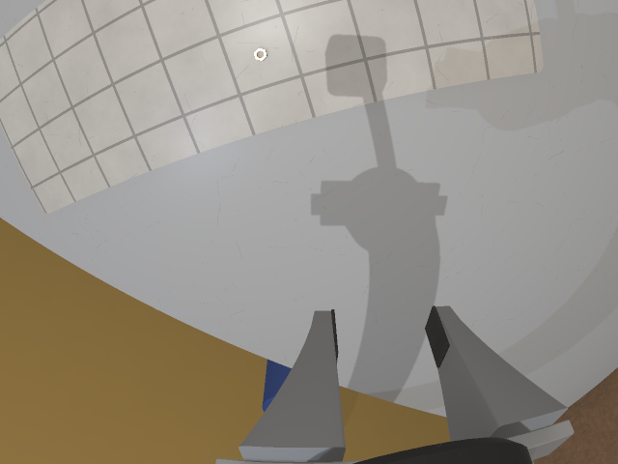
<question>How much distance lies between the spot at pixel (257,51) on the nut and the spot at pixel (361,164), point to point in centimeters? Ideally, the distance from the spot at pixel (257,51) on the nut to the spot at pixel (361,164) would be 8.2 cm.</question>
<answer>approximately 13.8 centimetres</answer>
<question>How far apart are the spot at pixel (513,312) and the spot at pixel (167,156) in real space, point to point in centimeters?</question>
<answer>approximately 47.5 centimetres</answer>
